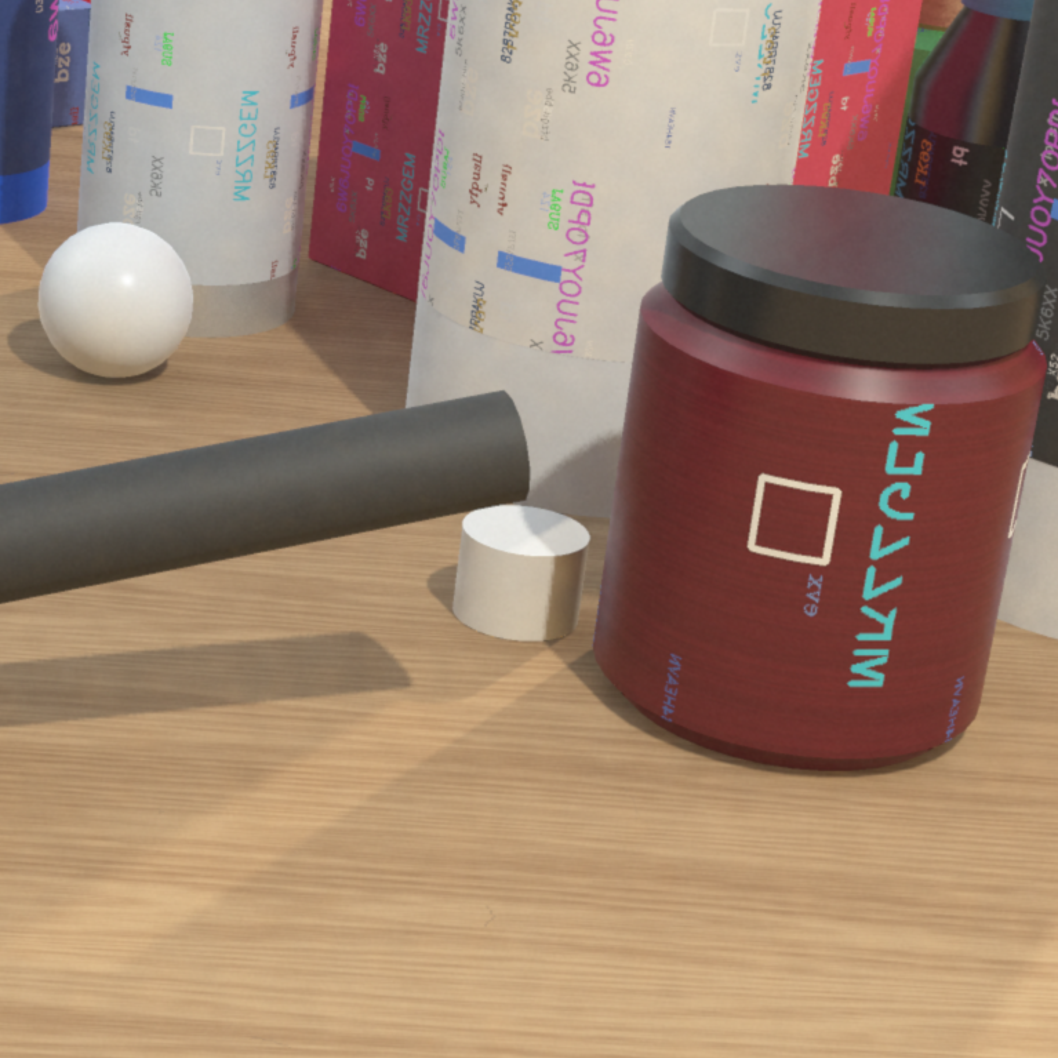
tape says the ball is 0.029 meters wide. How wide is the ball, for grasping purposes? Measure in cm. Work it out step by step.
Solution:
Real size ~ 2.9 cm (from the question)
No estimate is needed, so the answer is 2.9 cm.
